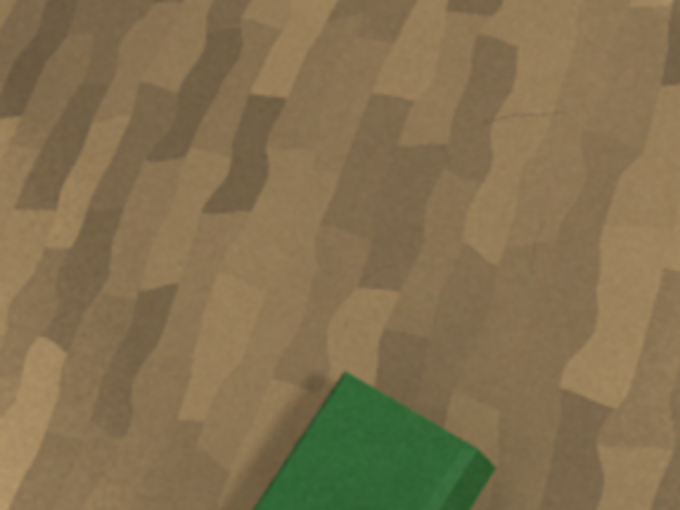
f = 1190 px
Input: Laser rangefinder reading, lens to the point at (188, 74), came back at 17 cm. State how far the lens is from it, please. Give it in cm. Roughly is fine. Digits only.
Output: 17
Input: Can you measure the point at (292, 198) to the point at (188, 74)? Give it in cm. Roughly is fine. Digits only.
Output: 3
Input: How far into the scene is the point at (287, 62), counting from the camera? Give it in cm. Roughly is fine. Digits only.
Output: 16
